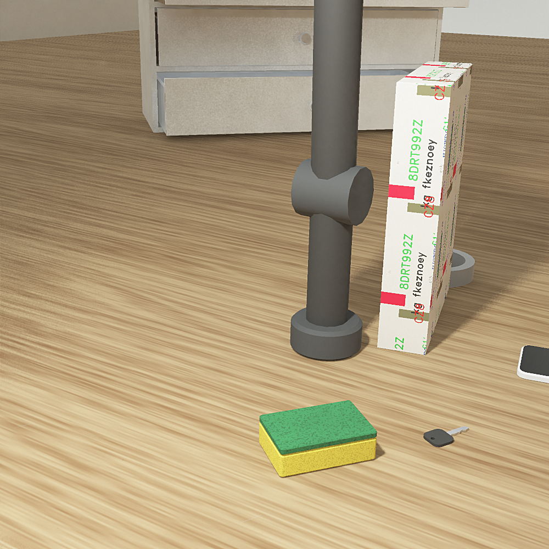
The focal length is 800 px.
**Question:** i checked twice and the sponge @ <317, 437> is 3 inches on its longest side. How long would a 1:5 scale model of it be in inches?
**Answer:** Going by the figure you gave, it's 0.6 inches.

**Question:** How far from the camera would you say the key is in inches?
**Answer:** Depth: 22.3 inches.

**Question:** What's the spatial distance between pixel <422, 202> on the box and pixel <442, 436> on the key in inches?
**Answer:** 7.5 inches

